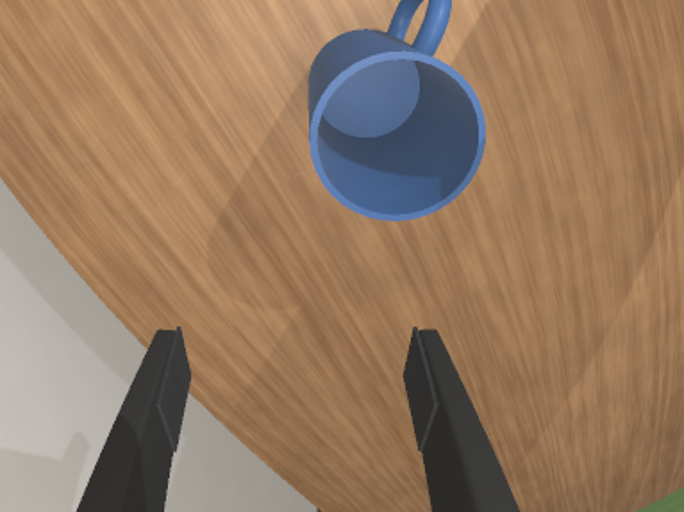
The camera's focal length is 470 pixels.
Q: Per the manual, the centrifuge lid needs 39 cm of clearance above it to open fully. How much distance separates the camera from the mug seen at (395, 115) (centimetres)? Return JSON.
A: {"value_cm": 28.1}
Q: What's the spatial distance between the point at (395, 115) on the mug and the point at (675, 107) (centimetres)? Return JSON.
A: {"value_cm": 22.6}
